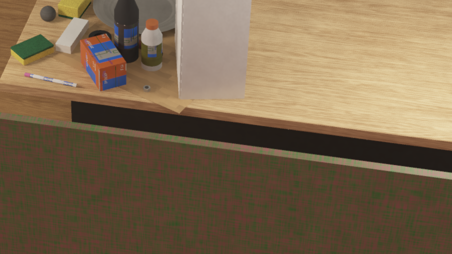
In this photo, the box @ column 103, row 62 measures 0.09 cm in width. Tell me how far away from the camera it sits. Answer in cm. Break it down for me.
0.09 cm can't be right, so I'll go by the picture.
Physical size ~ 9.3 cm
Endpoints: (87, 72), (118, 52)
Size in pixels = sqrt((118 - 87)**2 + (72 - 52)**2) = 37 px
Focal length ~ 1230 px
Depth = focal length * physical size / size in pixels = 1230 * 9.3 / 37 = 309.2 cm
